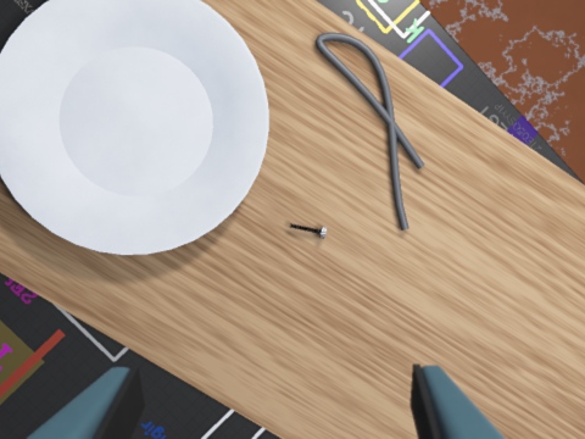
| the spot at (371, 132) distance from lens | 402 millimetres |
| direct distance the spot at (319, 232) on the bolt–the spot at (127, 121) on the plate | 170 millimetres |
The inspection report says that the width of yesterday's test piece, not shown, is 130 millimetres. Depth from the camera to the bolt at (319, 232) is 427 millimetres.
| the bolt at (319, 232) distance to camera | 427 millimetres |
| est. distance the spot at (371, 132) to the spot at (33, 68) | 276 millimetres |
